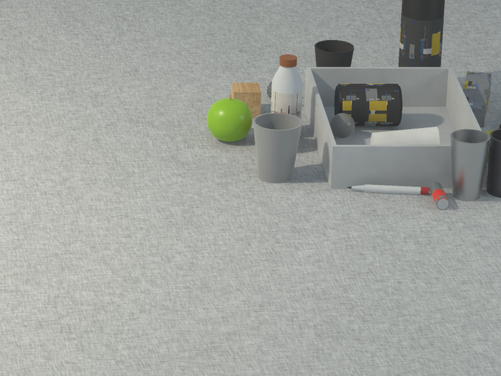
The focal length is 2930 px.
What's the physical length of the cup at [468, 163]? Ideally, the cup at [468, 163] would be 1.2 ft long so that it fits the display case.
close to 0.4 ft
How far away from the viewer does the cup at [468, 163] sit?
About 15.6 ft.
